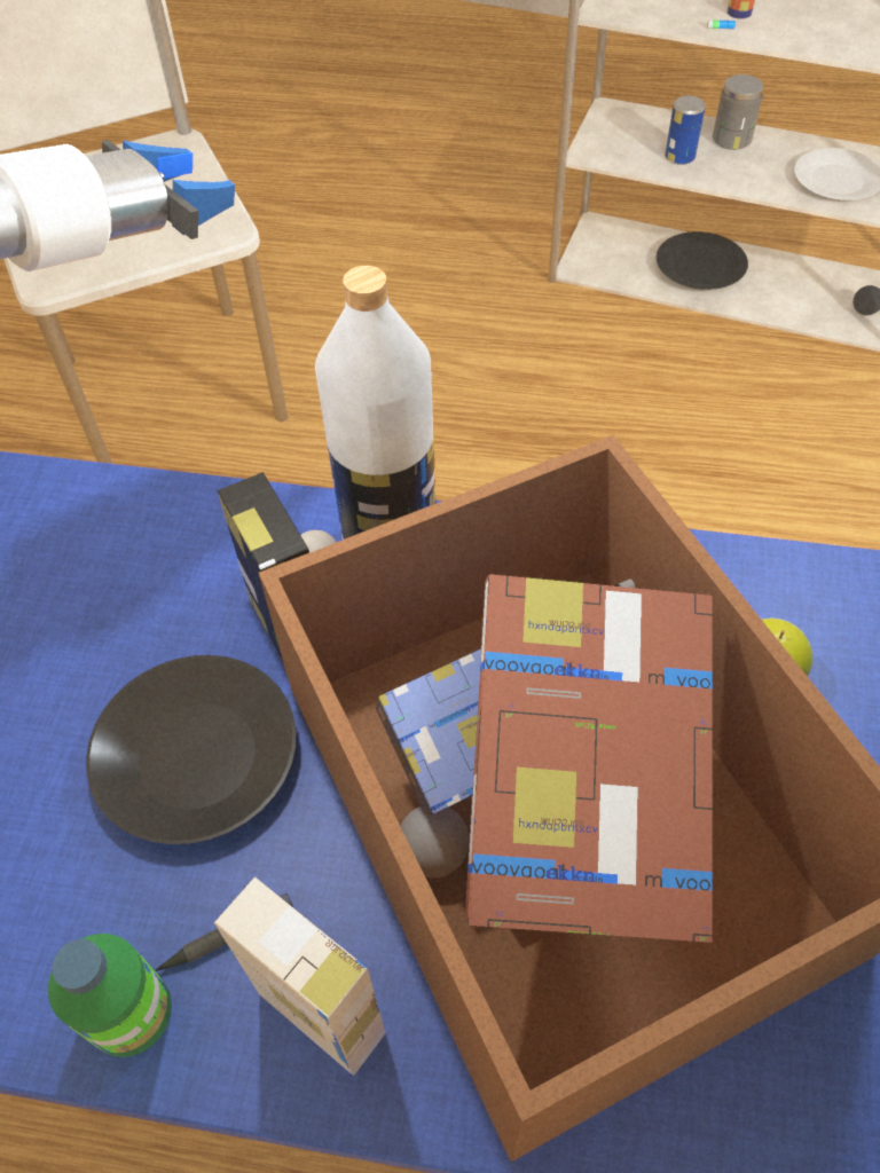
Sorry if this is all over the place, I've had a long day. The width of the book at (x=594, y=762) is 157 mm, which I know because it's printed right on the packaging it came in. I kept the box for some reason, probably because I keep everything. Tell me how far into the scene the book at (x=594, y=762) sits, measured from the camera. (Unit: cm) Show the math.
True size = 15.7 cm (as stated)
Opposite edges: (476, 750), (711, 765)
Size in pixels = √((711 - 476)² + (765 - 750)²) = 235 px
Focal length ≈ 1050 px
Depth = focal length · true size / size in pixels = 1050 · 15.7 / 235 = 70.1 cm
